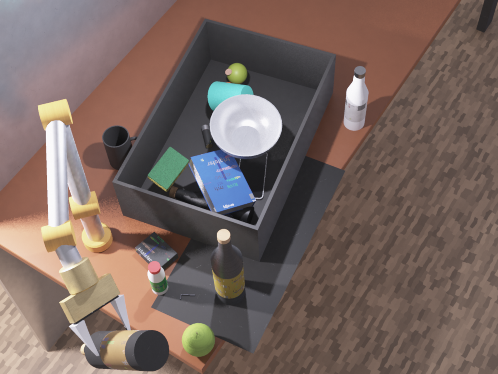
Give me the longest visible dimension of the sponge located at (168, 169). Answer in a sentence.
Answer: The overall length of the sponge located at (168, 169) works out to 0.1m.
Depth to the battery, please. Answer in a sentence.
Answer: The battery is at a depth of 2.39m.
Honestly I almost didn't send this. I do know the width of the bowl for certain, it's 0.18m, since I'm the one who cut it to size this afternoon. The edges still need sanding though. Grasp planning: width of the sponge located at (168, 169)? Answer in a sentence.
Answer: Width-wise, the sponge located at (168, 169) comes in at 0.07m.
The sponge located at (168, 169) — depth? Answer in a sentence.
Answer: Seen from the camera, the sponge located at (168, 169) lies at a depth of 2.17m.
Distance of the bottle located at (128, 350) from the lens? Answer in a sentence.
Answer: The bottle located at (128, 350) sits 1.78m from the camera.
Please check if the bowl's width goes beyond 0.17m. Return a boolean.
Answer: True
